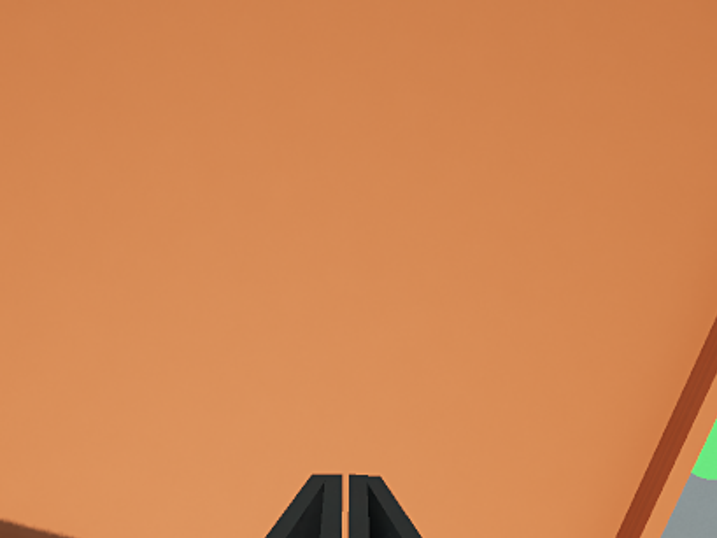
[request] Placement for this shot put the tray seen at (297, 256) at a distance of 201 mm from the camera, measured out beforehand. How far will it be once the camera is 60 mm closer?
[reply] That would be 141 mm.
